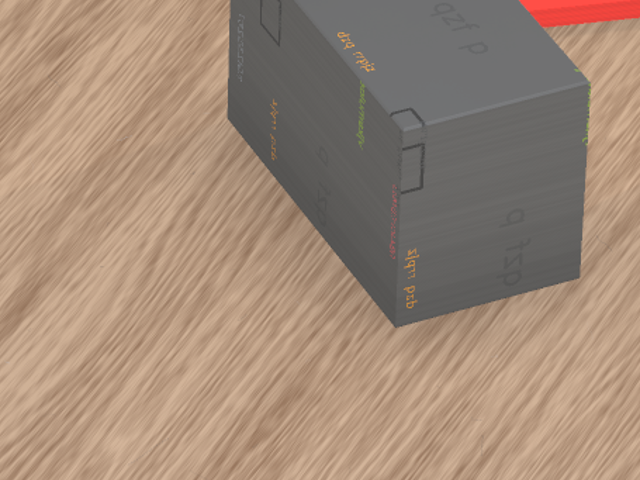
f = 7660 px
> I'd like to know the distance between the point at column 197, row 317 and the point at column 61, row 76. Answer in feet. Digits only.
0.5
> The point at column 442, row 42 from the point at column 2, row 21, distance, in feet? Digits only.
0.7
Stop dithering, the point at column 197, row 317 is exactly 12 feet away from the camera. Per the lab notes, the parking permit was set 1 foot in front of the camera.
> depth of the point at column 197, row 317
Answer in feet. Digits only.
12
